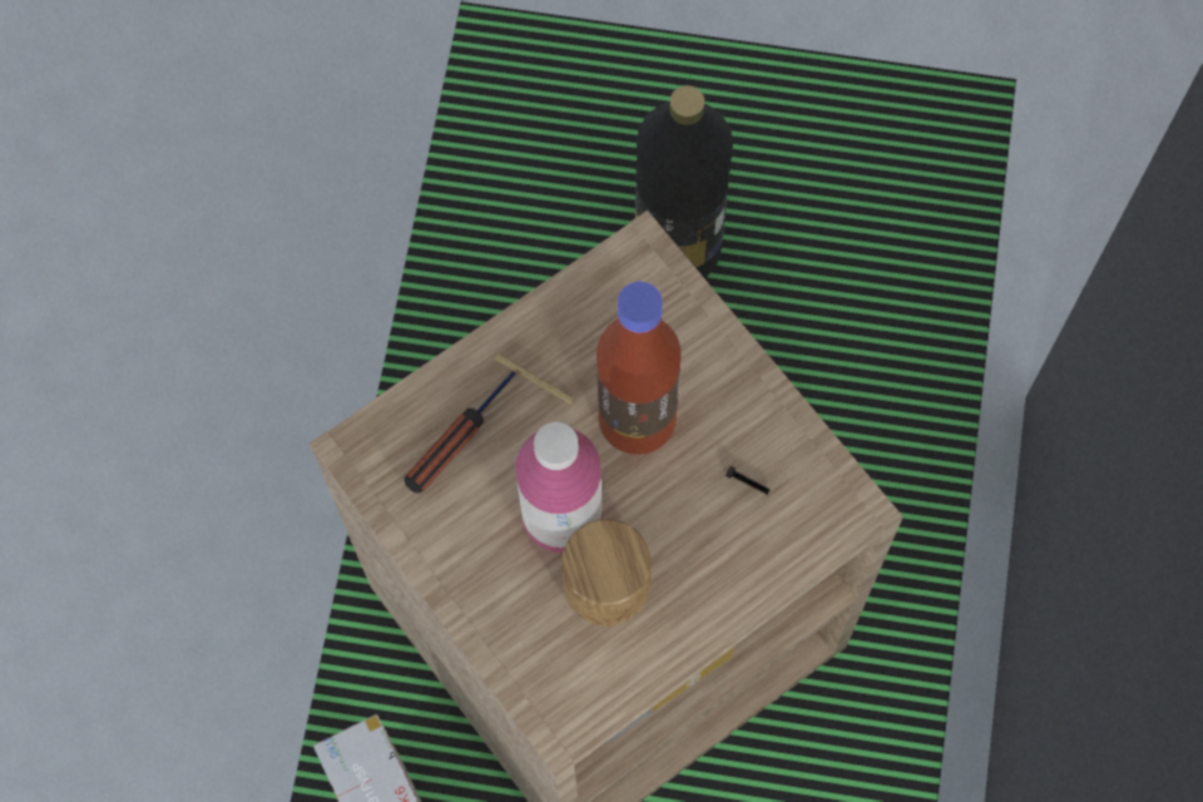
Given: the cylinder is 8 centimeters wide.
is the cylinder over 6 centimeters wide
yes

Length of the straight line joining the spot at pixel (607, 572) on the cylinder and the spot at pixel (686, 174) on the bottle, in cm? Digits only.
65

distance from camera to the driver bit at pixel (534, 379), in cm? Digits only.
209

